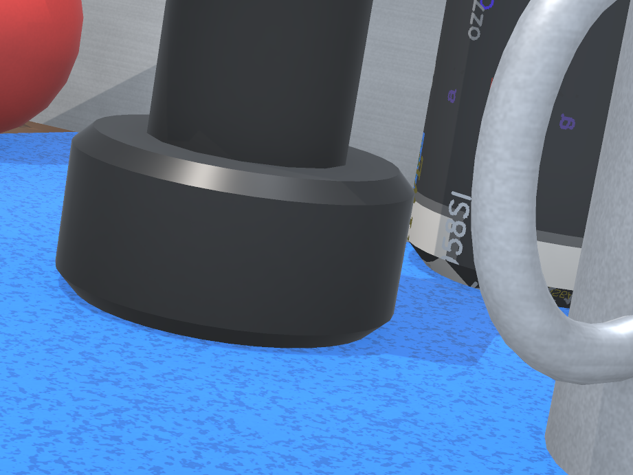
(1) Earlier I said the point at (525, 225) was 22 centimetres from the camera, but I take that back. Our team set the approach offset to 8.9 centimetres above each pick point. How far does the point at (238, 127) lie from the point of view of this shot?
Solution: approx. 32.9 centimetres
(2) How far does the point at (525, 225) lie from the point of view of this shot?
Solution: approx. 24.2 centimetres
